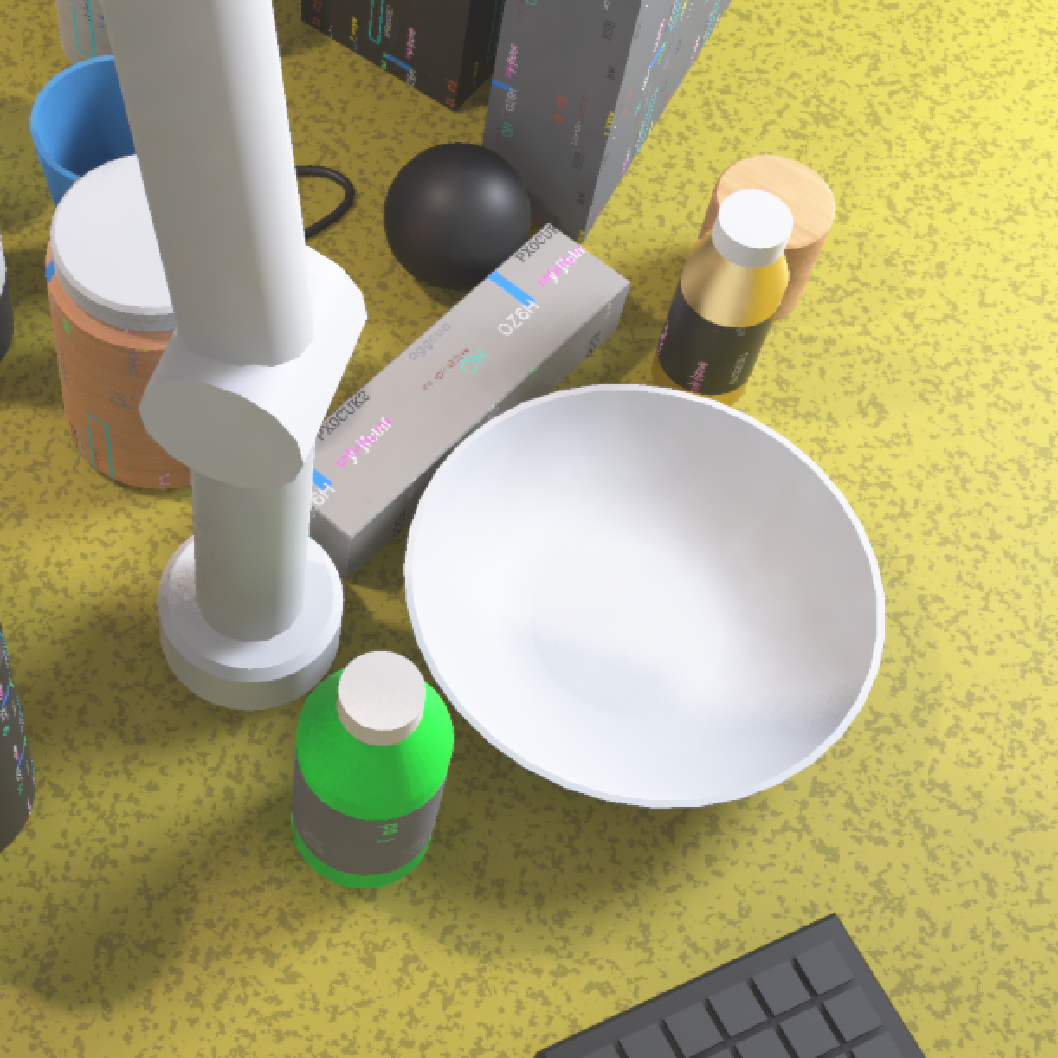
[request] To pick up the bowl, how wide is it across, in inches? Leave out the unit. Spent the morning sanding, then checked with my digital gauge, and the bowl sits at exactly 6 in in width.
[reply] 6
